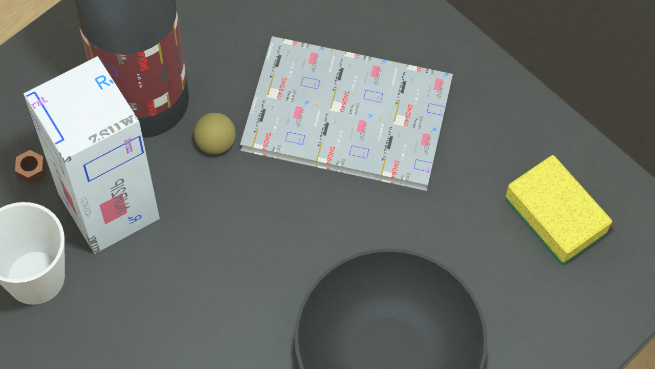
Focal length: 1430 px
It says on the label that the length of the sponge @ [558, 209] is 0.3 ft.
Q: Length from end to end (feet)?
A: 0.3 ft
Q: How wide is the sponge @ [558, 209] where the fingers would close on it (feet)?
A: 0.2 ft
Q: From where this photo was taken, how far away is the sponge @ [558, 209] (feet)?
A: 4.4 ft
